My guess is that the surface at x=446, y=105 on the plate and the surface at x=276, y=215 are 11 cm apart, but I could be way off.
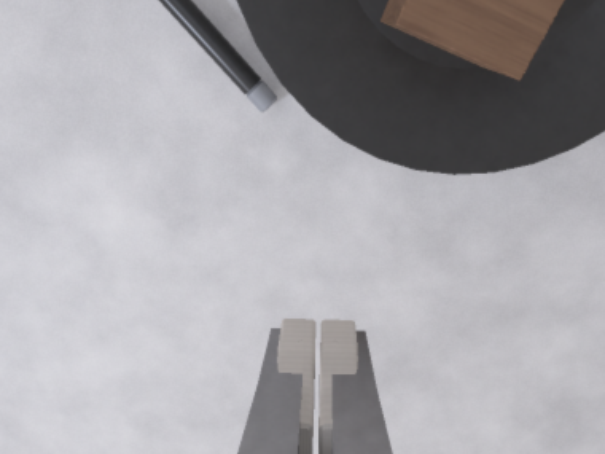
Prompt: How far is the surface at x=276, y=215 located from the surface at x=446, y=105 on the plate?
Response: 9.3 cm

